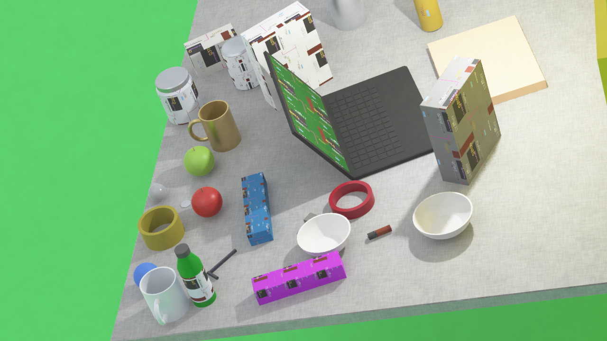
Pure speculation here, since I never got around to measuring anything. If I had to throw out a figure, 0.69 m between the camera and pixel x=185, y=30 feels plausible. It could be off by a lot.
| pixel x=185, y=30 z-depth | 5.34 m. |
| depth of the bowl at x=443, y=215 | 3.22 m. |
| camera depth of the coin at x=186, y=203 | 3.48 m. |
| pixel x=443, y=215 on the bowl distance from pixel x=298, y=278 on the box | 0.32 m. |
